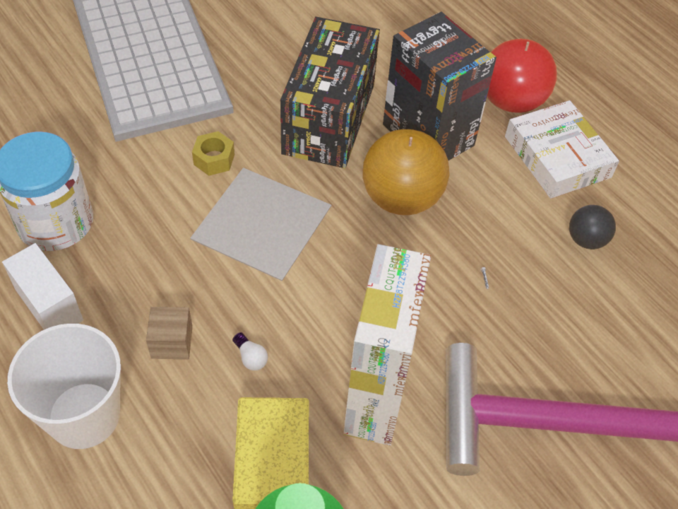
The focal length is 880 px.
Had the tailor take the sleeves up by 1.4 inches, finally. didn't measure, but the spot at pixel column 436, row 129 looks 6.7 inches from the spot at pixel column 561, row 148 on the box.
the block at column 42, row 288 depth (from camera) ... 30.1 inches.
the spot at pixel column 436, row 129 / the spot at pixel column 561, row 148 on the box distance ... 5.3 inches.
